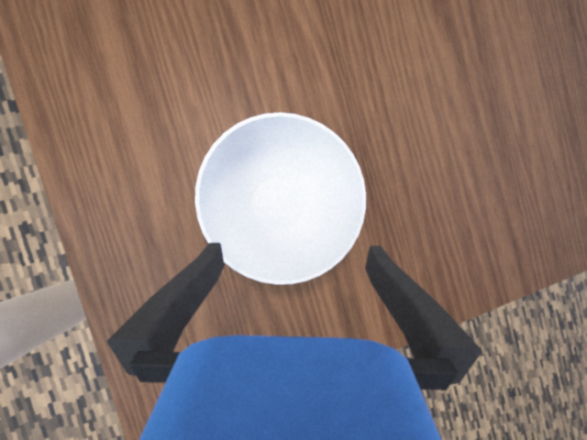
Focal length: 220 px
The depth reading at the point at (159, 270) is 0.27 m.
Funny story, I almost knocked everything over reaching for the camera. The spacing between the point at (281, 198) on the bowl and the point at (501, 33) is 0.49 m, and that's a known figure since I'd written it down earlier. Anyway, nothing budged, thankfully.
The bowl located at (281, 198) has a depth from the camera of 0.32 m.
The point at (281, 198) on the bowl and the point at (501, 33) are 0.49 m apart.
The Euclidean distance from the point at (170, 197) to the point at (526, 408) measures 2.16 m.
